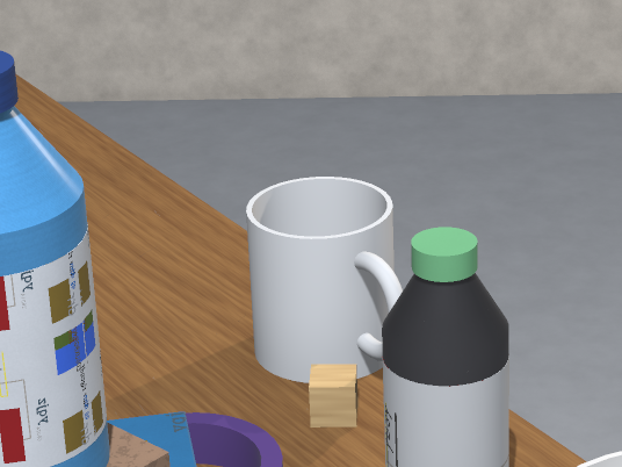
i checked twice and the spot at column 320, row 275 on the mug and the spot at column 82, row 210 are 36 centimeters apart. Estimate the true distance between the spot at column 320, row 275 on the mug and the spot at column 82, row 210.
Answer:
It's 36 centimeters.
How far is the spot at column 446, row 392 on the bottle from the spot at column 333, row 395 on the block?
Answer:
12.1 centimeters
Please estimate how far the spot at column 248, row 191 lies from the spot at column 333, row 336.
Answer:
I get 221.3 centimeters.
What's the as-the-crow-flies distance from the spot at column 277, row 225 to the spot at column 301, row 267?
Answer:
I get 5.9 centimeters.
